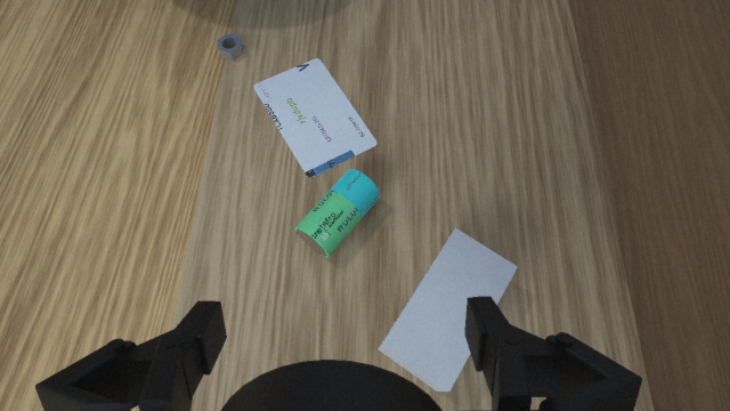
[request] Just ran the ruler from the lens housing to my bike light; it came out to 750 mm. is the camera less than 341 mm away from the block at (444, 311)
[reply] Yep
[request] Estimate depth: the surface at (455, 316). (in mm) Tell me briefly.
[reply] Around 226 mm.
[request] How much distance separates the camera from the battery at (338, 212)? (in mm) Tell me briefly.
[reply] That's 252 mm.
